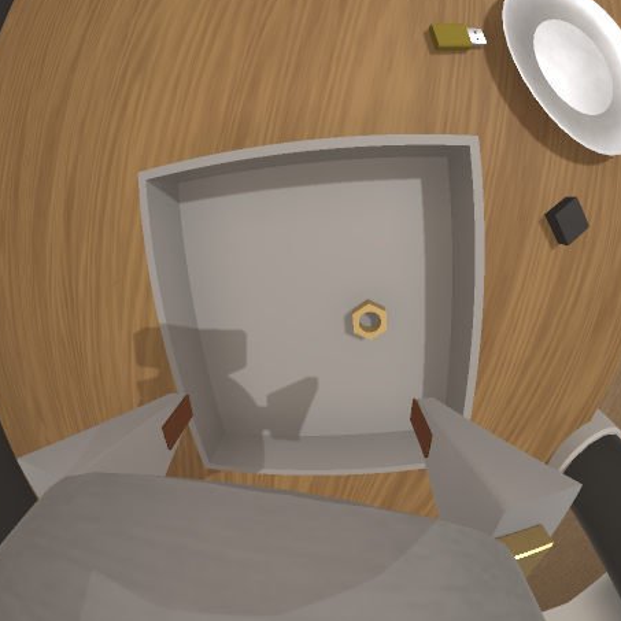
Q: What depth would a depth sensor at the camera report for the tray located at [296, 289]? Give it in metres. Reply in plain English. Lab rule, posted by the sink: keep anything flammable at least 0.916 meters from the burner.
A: Estimated at 0.189 meters.
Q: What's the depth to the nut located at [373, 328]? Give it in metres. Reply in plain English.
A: 0.186 meters, roughly.
